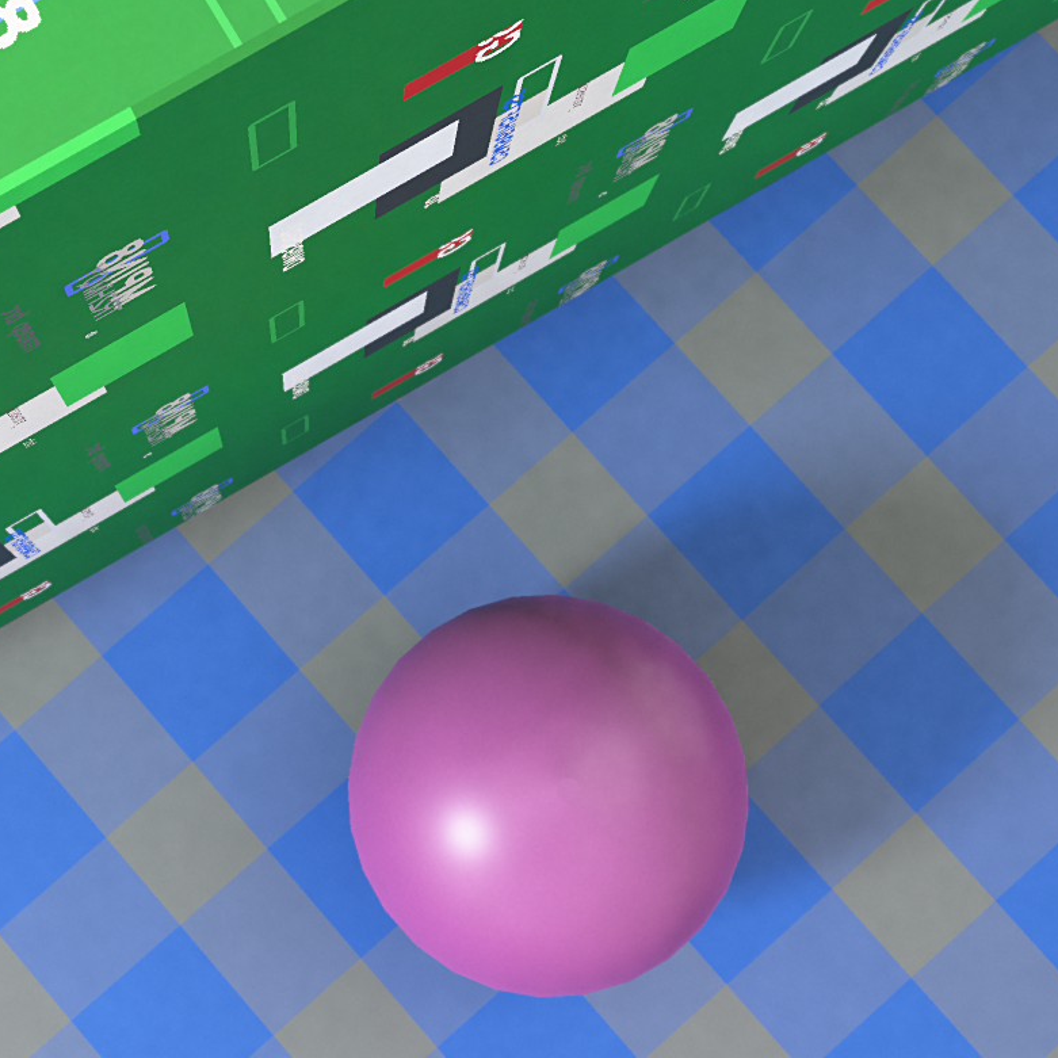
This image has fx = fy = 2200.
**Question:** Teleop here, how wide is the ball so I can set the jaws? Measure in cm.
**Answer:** 5.4cm

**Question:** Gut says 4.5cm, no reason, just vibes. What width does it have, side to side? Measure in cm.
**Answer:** 5.4cm

